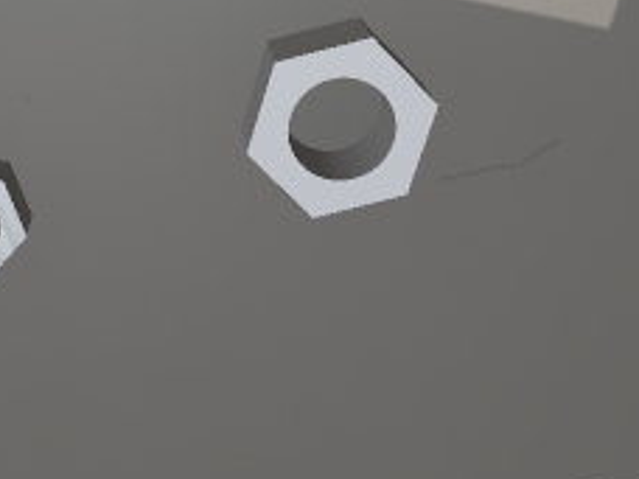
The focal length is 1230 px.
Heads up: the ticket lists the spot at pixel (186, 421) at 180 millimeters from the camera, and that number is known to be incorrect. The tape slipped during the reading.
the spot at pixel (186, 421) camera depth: 163 millimeters
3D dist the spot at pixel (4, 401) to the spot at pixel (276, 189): 46 millimeters
